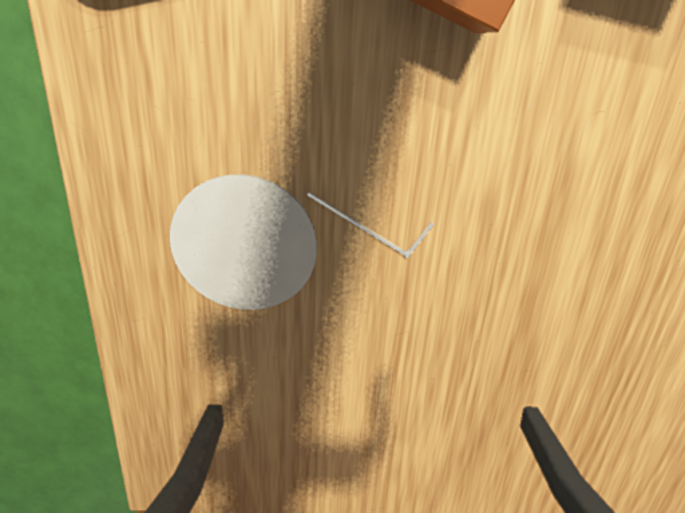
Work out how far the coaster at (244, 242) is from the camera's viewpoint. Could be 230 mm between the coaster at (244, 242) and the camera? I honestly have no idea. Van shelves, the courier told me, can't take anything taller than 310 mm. Roughly 330 mm.
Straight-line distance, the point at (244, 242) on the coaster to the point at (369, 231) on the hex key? Roughly 89 mm.
